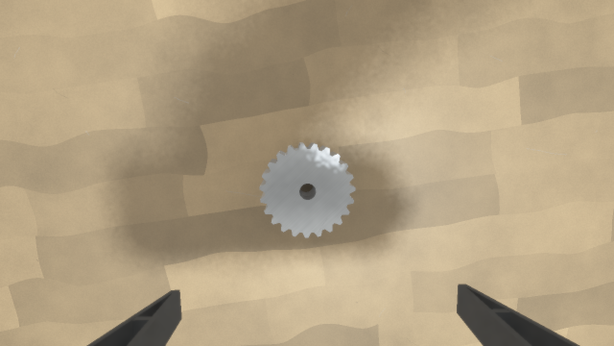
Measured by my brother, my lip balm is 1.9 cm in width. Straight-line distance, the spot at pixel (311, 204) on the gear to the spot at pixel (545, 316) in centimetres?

18.4

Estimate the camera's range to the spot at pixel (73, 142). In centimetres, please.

18.6

